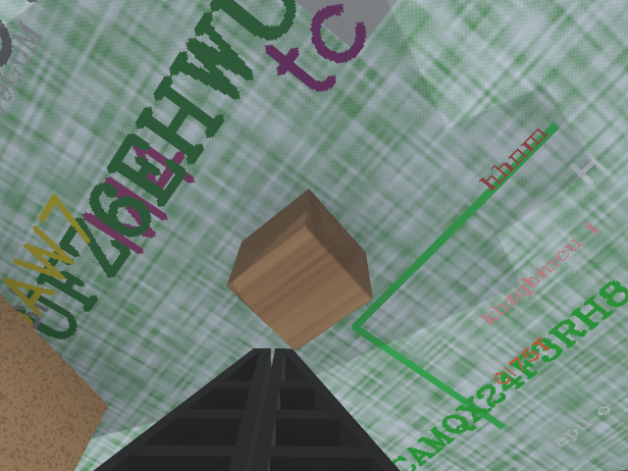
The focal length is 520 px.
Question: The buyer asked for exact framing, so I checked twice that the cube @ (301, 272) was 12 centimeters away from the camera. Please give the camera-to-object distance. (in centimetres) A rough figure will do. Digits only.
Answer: 12

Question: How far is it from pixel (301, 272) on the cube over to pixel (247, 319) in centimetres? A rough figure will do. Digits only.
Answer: 4

